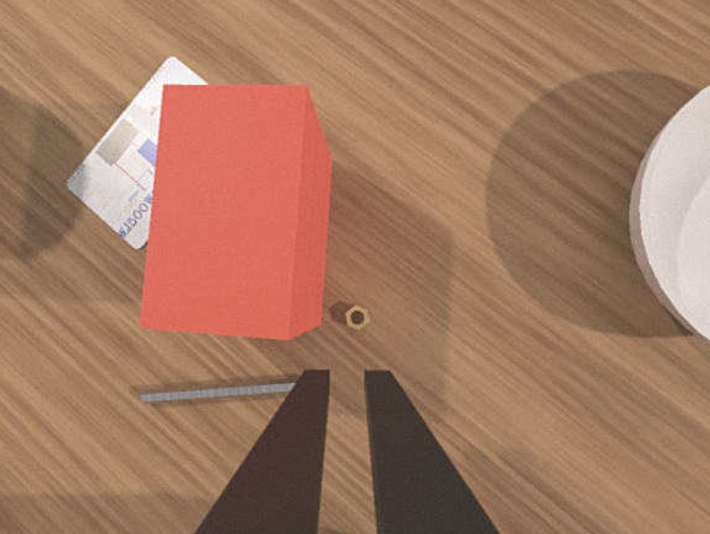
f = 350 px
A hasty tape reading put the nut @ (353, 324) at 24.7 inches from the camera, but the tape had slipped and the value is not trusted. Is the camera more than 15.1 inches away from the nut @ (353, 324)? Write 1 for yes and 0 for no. 0
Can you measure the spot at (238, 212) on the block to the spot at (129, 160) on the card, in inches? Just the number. 4.3
